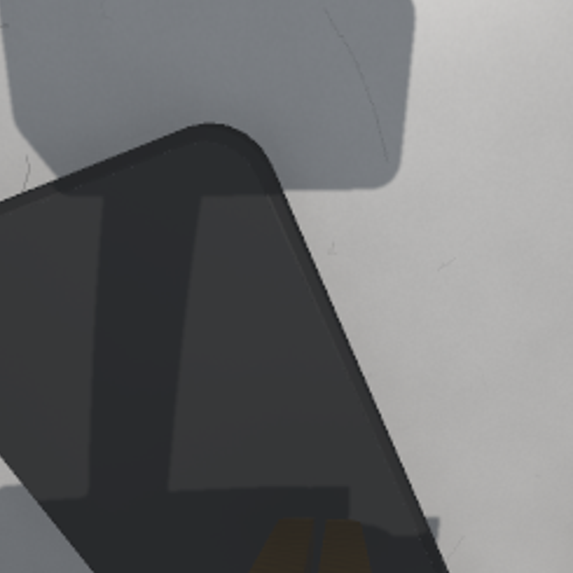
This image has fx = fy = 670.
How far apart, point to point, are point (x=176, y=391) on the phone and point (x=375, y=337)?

around 41 millimetres

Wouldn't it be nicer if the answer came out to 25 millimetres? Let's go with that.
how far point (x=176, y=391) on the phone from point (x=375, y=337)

around 41 millimetres

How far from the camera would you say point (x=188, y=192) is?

around 122 millimetres

